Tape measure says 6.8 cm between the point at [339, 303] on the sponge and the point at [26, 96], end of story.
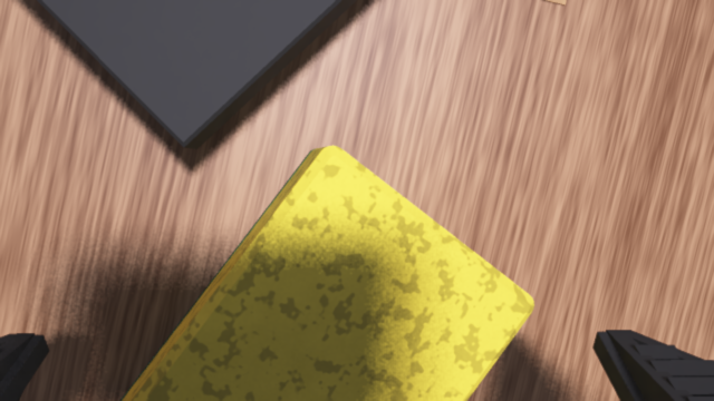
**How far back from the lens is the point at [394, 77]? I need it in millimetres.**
Depth: 108 millimetres.

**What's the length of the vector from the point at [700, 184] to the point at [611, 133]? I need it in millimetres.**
I get 24 millimetres.

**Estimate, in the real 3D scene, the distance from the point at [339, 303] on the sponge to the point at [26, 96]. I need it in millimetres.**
The answer is 68 millimetres.

